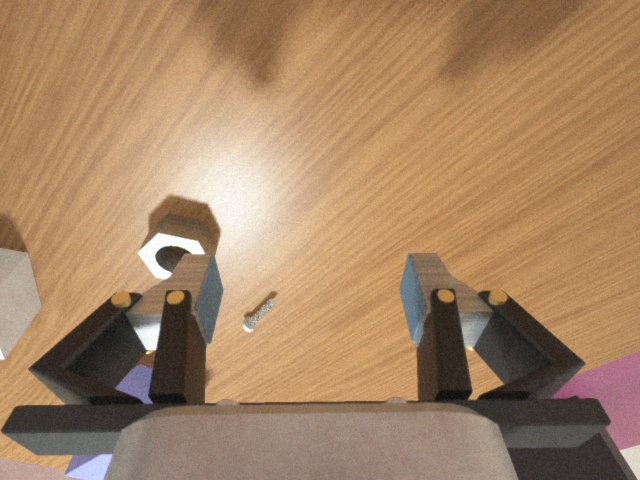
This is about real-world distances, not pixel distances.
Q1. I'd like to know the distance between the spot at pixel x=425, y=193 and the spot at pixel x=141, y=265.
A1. approximately 16.7 centimeters

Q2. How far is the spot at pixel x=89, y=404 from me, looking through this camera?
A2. approximately 8 centimeters

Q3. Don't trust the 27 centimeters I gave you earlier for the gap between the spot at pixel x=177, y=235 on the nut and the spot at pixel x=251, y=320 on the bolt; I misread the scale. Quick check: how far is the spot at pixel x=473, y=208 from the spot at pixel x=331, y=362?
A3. approximately 16.9 centimeters

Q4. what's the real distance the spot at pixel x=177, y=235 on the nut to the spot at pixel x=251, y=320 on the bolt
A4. approximately 8.8 centimeters

